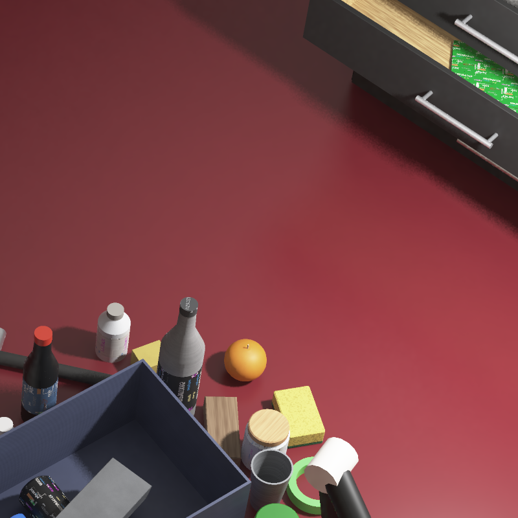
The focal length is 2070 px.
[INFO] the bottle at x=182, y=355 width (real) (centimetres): 7
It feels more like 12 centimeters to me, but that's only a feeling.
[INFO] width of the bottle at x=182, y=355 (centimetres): 7
